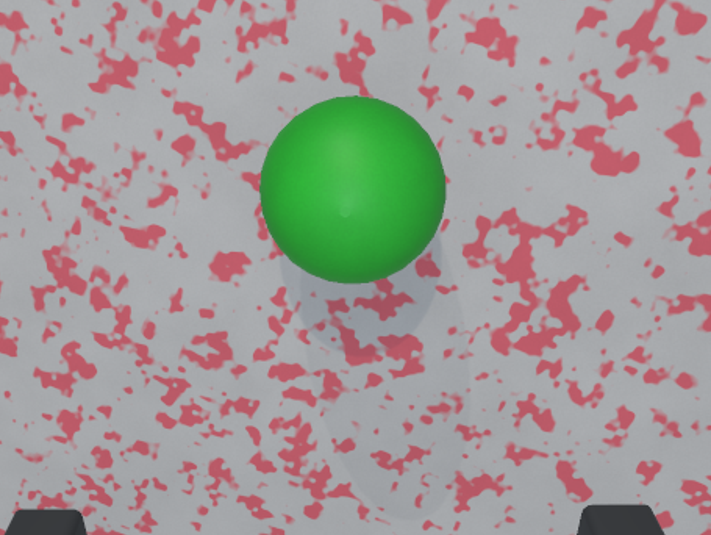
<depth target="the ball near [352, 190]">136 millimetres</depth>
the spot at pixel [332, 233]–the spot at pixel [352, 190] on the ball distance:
10 millimetres
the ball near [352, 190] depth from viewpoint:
136 millimetres
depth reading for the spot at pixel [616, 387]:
189 millimetres
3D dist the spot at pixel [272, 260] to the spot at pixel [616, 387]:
97 millimetres
